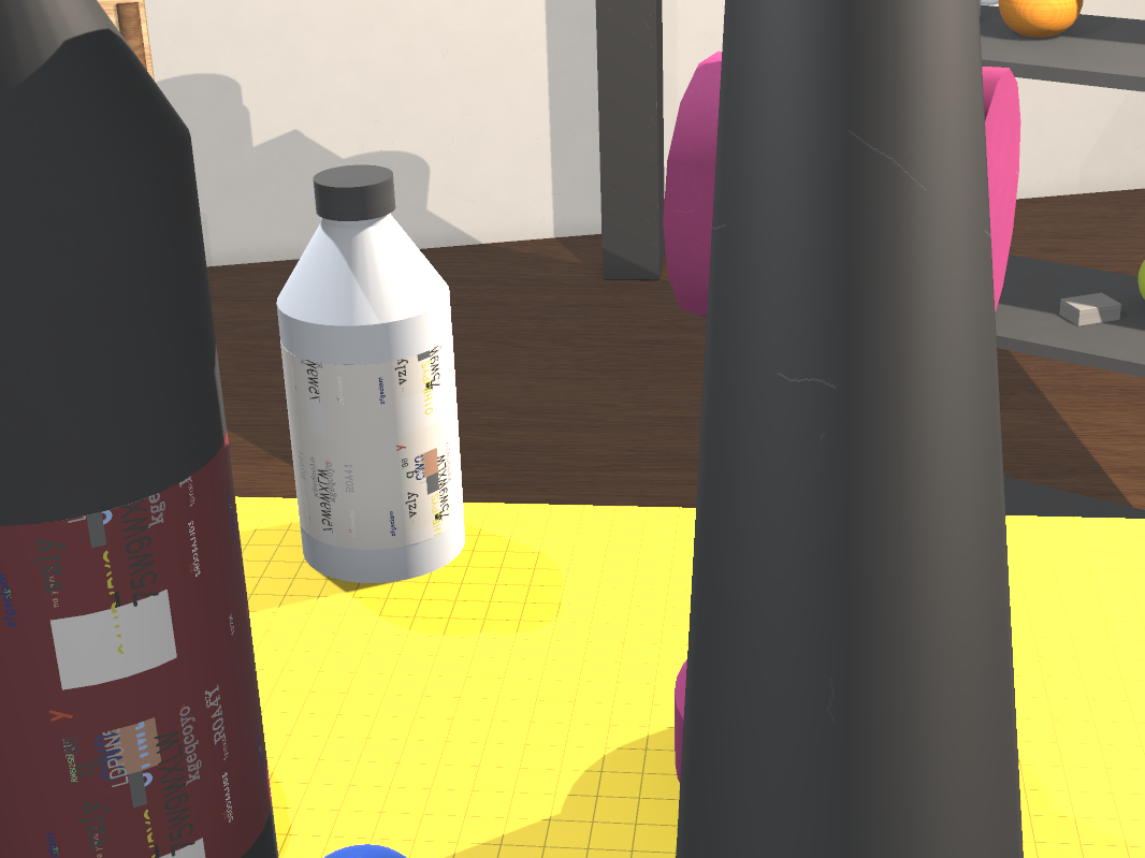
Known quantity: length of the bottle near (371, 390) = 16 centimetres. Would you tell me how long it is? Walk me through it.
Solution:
Actual size ≈ 16.0 cm (as stated)
No estimate is needed, so the answer is 16.0 cm.
